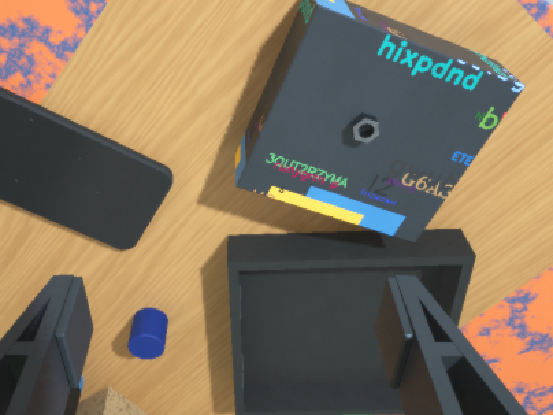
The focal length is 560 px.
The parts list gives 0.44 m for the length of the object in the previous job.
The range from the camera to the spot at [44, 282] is 0.39 m.
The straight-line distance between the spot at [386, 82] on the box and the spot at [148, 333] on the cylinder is 0.24 m.
